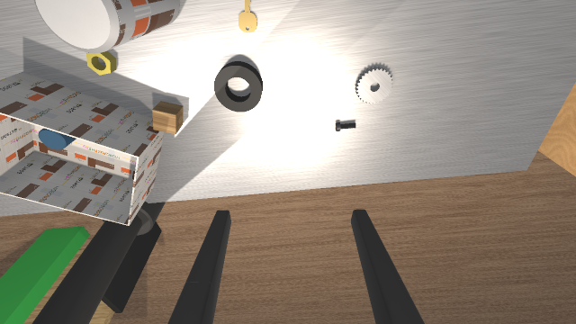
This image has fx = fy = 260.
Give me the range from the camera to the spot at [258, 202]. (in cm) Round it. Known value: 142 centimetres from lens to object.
142 centimetres
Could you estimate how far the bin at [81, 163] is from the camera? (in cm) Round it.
37 centimetres
